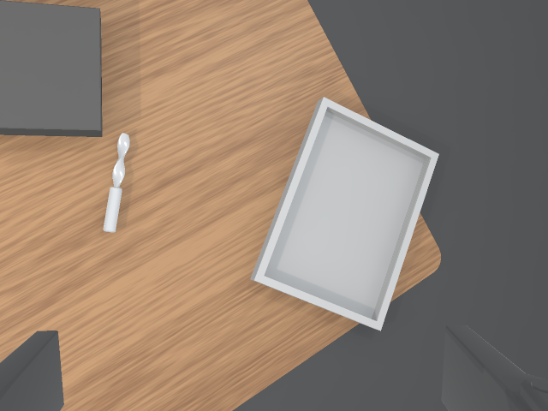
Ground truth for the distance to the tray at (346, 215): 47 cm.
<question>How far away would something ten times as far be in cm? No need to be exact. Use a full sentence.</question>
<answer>That comes to 470 cm.</answer>
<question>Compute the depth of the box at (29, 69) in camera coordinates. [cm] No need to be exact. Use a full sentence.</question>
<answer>The depth at the box at (29, 69) is 38 cm.</answer>
